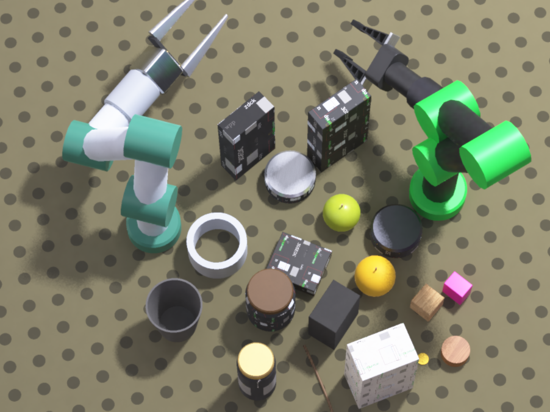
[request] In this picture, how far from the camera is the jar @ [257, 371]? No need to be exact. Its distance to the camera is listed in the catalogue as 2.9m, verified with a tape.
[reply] 2.9m
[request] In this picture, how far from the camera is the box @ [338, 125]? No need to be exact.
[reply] 3m
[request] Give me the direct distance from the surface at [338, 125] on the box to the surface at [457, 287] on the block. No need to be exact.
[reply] 0.3m
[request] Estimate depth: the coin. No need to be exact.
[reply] 3m
